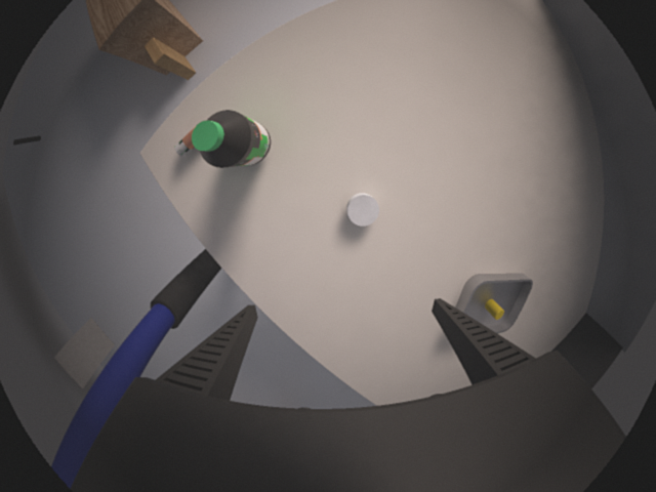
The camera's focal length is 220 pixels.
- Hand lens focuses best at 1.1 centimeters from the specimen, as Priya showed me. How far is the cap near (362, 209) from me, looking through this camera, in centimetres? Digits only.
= 33
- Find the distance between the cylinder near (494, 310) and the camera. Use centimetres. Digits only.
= 40.5
